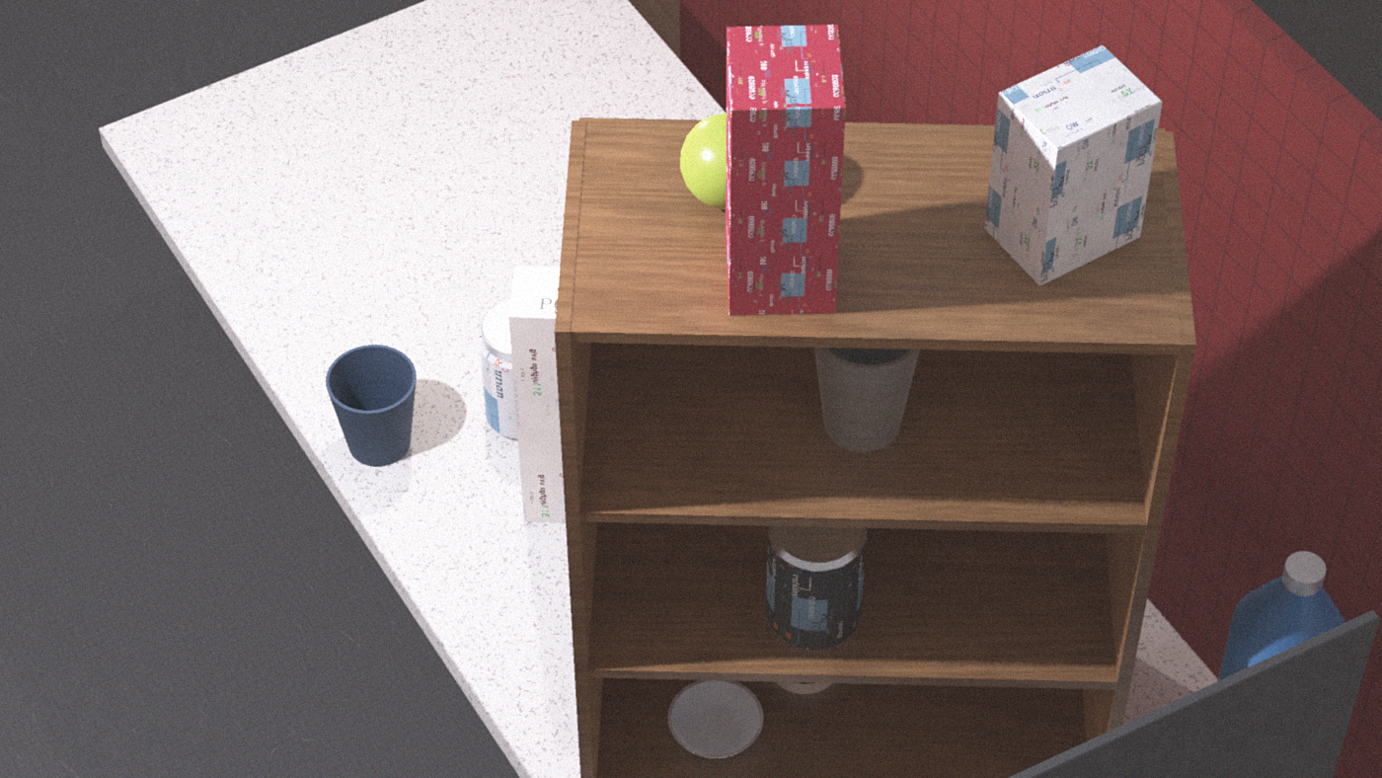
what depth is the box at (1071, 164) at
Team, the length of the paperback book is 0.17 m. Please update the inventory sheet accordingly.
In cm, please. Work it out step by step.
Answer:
True size ≈ 15.1 cm
Opposite edges: (1061, 275), (1084, 54)
Apparent size = √((1084 − 1061)² + (275 − 54)²) = 222 px
Focal length ≈ 2920 px
Distance from the camera = focal length × true size ÷ apparent size = 2920 × 15.1 ÷ 222 = 198.6 cm
